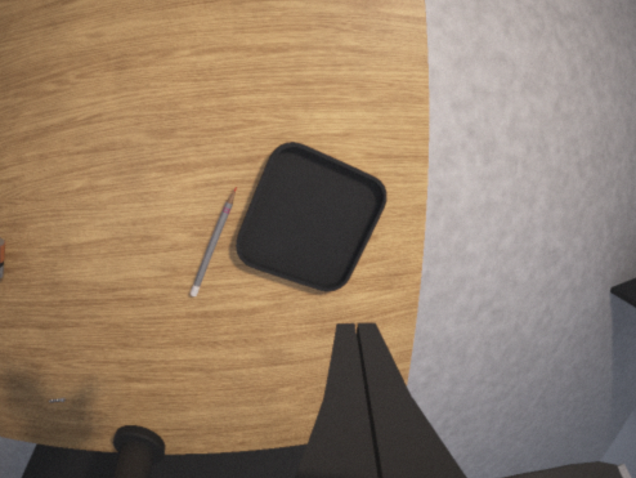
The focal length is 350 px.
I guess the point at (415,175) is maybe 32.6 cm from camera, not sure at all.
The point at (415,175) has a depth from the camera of 41.5 cm.
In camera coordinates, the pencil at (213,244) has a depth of 38.6 cm.
